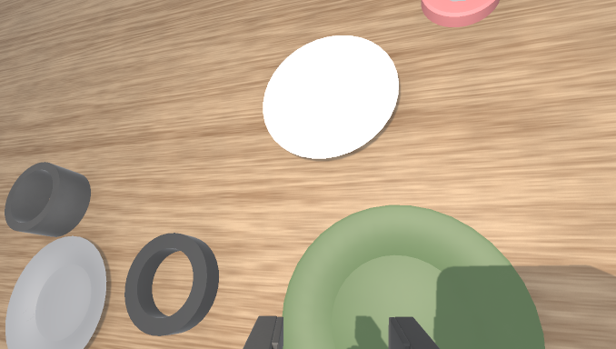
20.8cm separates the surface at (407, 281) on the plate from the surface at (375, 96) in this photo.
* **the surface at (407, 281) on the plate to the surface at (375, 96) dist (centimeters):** 20.8
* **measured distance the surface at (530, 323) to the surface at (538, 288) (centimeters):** 3.5
